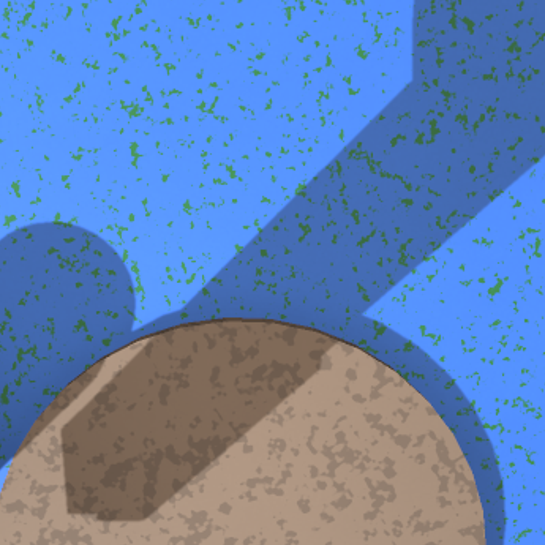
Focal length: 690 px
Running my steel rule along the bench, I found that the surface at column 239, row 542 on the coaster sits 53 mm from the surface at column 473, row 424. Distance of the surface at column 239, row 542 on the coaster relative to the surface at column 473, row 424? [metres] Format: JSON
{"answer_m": 0.053}

